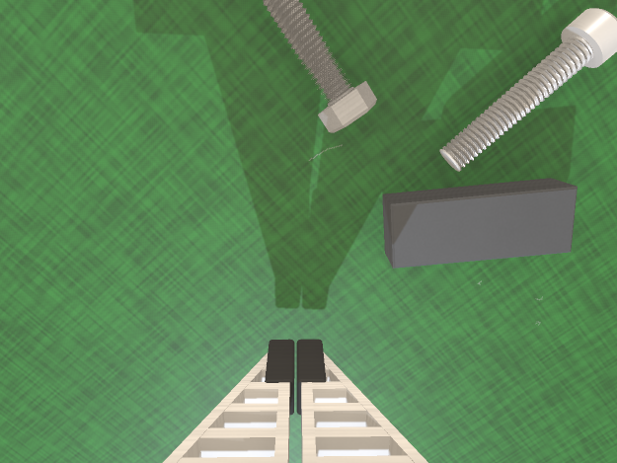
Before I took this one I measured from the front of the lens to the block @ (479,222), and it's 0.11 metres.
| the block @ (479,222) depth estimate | 0.11 metres. |
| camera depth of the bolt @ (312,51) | 0.1 metres. |
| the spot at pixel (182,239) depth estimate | 0.13 metres. |
